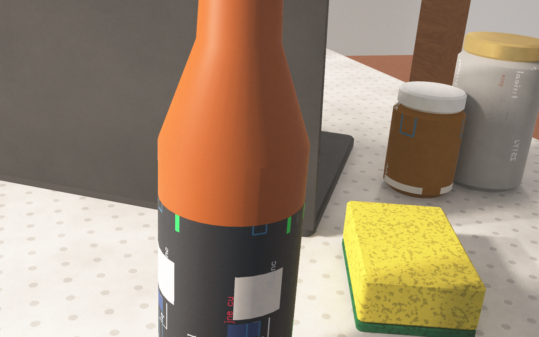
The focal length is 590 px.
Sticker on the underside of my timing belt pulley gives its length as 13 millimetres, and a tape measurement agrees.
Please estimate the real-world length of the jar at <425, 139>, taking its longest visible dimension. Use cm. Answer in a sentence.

It comes to about 10.6 cm.

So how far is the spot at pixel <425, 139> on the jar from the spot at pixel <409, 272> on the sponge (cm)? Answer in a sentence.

It comes to 19.5 cm.

